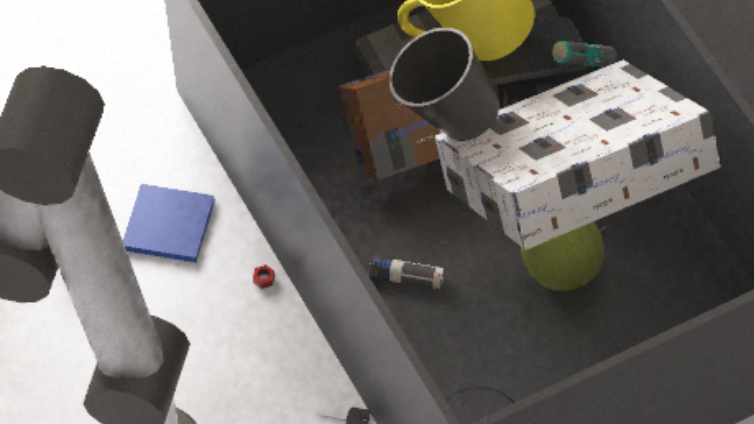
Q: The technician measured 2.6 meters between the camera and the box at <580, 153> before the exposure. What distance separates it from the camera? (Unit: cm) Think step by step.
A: Distance ~ 260.0 cm, as given
So the depth is 260.0 cm.
